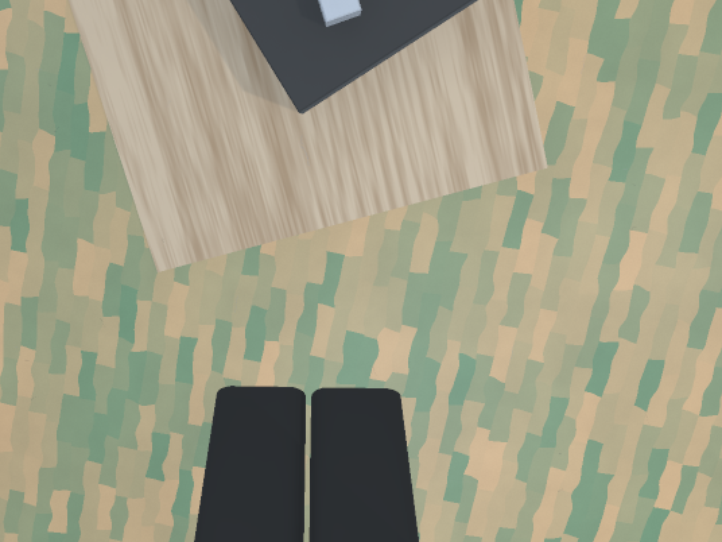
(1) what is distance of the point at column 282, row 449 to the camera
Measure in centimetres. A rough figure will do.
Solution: The depth is 8 cm.
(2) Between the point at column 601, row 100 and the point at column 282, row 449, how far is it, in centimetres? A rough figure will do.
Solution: The distance is about 35 cm.
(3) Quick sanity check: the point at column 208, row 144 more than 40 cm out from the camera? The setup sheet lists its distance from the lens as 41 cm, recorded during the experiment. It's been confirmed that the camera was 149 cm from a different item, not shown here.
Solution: Yep
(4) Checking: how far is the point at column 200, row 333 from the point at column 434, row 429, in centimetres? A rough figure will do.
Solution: 17 cm
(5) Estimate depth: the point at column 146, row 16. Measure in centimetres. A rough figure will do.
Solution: 39 cm.
